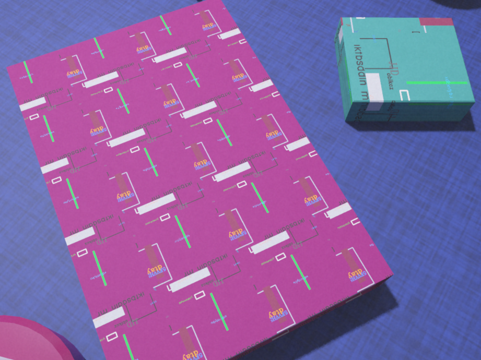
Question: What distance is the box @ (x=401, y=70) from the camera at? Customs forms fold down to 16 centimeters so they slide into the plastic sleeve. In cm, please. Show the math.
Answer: Physical size: about 8.9 cm
Edge pixels: (338, 69), (466, 69)
Size in the image = 466 - 338 = 128 px
Focal length: about 490 px
Depth = focal length * physical size / size in the image = 490 * 8.9 / 128 = 34.1 cm
